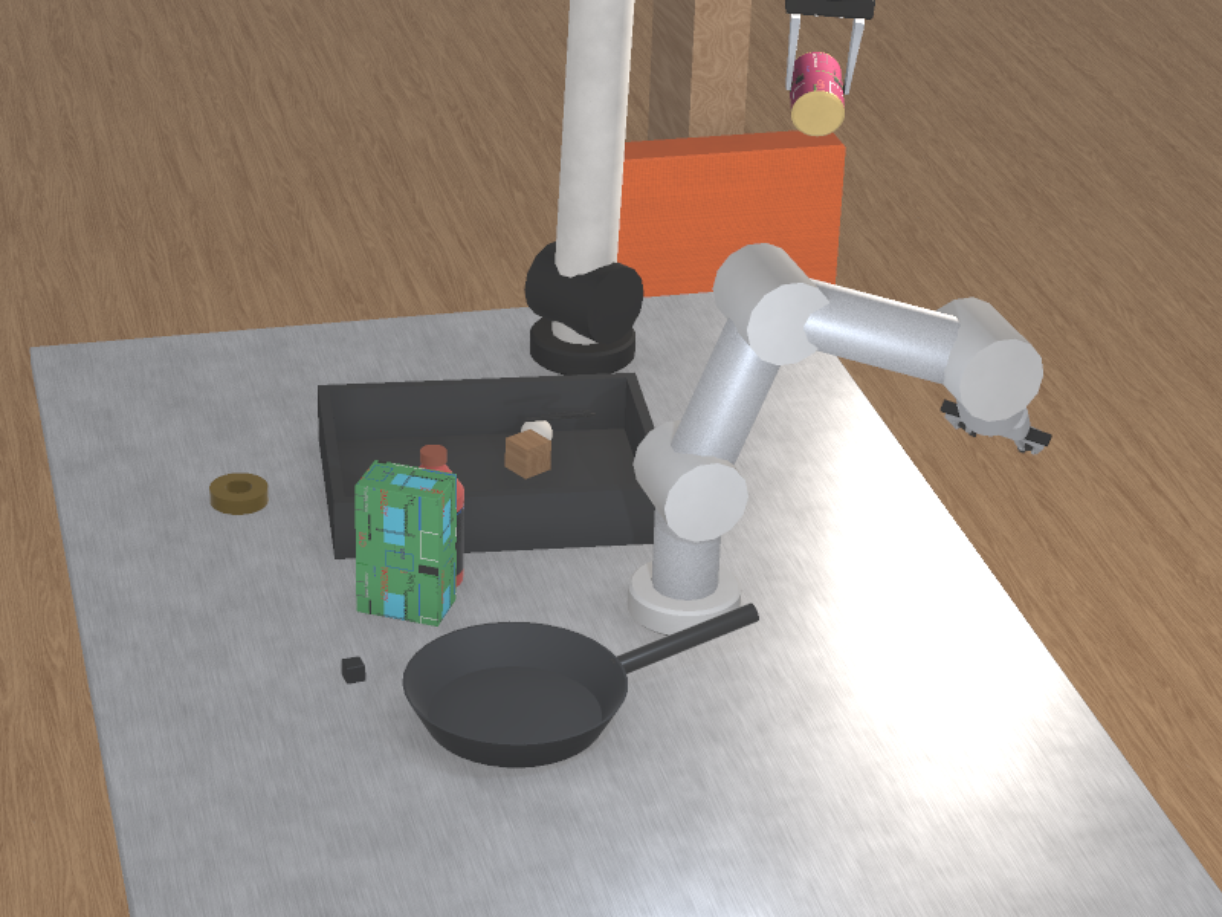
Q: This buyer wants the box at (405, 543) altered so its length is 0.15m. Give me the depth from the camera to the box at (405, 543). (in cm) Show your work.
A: Physical size ≈ 17.6 cm
Opposite edges: (405, 465), (405, 619)
Size in the image = 619 − 465 = 154 px
Focal length ≈ 2890 px
Distance = focal length × physical size ÷ size in the image = 2890 × 17.6 ÷ 154 = 330.3 cm
